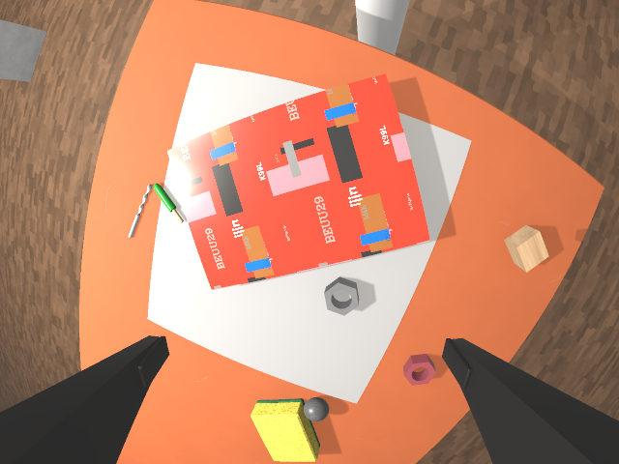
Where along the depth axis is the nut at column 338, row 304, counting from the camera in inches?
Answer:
12.5 in
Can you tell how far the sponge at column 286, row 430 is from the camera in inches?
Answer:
13.5 in
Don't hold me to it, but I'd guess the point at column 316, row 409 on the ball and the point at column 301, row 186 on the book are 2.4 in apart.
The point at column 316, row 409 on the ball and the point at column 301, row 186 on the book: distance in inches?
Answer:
10.2 in
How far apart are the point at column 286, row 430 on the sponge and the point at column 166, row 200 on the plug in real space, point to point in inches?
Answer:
12.4 in
